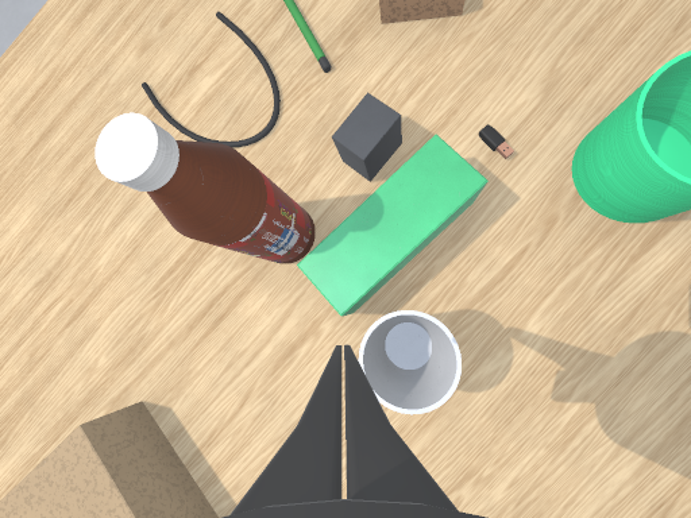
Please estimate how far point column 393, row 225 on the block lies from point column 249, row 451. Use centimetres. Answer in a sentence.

Measured in 3D, the distance from point column 393, row 225 on the block to point column 249, row 451 is 24.1 centimeters.

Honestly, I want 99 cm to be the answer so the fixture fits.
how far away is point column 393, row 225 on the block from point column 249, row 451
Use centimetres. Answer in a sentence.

The direct distance between point column 393, row 225 on the block and point column 249, row 451 works out to 24.1 centimeters.

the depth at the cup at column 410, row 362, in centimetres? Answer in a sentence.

In camera coordinates, the cup at column 410, row 362 has a depth of 28.3 centimeters.

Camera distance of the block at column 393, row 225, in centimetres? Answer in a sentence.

The depth at the block at column 393, row 225 is 24.5 centimeters.

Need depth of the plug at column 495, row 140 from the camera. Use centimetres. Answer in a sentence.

The z-distance from the camera to the plug at column 495, row 140 is 28.6 centimeters.

